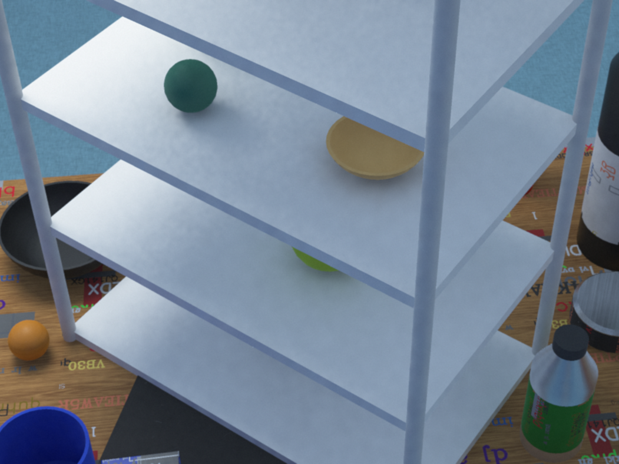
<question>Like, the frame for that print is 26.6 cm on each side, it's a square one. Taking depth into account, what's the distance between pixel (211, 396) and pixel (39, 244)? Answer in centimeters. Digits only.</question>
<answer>28.8</answer>
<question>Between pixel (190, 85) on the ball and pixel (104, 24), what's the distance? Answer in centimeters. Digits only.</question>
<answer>179.4</answer>
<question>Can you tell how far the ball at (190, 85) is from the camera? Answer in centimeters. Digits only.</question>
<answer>100.6</answer>
